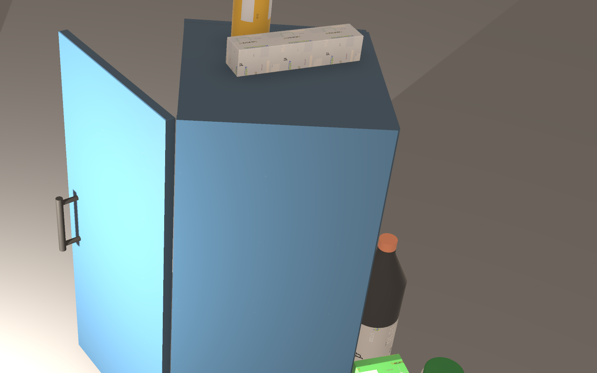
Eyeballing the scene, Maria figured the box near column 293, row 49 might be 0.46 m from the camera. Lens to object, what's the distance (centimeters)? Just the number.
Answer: 114.2
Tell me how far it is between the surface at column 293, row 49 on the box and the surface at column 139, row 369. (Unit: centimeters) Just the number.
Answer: 56.4
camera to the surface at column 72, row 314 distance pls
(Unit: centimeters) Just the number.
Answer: 160
